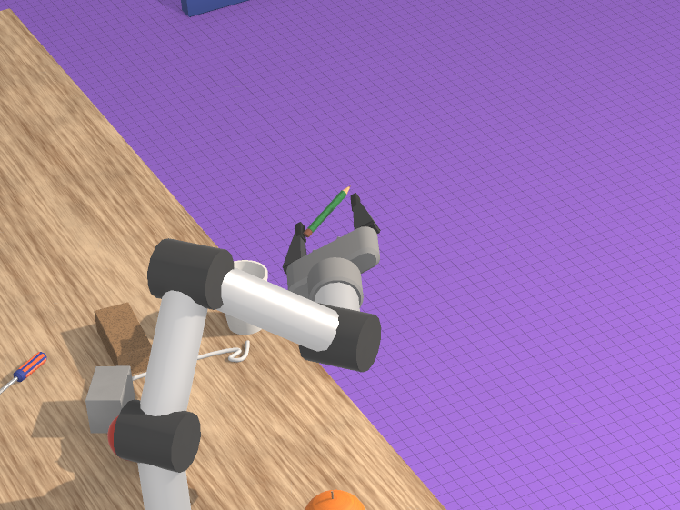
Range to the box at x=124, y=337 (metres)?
3.04
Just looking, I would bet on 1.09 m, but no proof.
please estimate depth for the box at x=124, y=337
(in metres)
3.04
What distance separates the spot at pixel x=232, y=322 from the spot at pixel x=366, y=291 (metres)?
1.59
